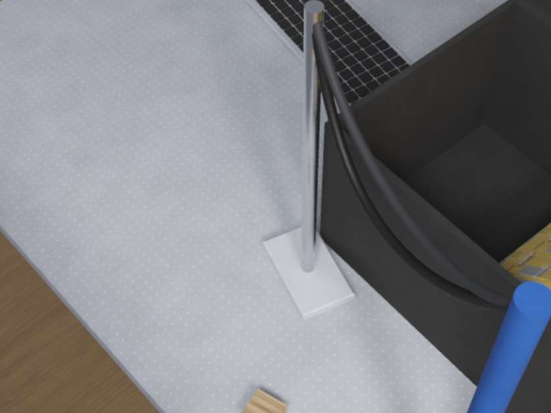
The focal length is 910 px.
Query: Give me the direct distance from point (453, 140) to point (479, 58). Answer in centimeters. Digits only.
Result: 14.4
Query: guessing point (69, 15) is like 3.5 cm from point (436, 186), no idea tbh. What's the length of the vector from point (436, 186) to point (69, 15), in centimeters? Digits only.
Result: 61.8
